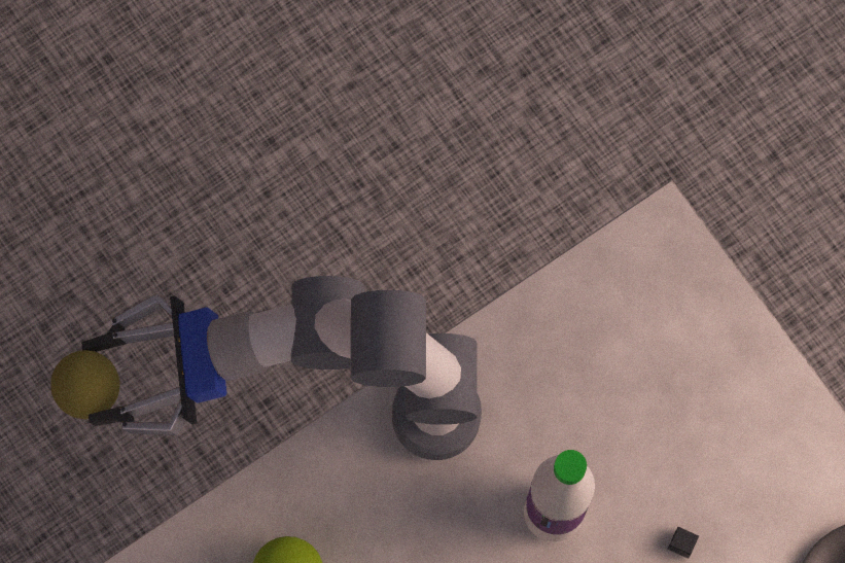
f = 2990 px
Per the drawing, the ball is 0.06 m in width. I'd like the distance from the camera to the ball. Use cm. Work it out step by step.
Actual span ≈ 6.0 cm, as given
Opposite edges: (54, 397), (115, 369)
Apparent span = √((115 - 54)² + (397 - 369)²) = 67 px
Depth = focal length · actual span / apparent span = 2990 · 6.0 / 67 = 267.8 cm
